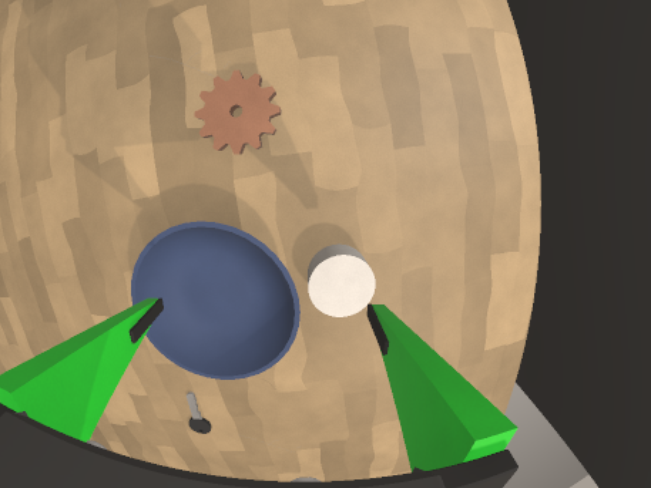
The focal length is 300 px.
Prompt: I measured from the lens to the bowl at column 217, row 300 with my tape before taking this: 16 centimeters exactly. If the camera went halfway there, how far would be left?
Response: 8 centimeters

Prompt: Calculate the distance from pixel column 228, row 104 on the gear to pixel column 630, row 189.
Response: 50.4 centimeters

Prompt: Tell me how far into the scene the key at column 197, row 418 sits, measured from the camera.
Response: 18.5 centimeters

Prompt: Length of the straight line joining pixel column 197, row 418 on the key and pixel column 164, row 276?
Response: 11.8 centimeters

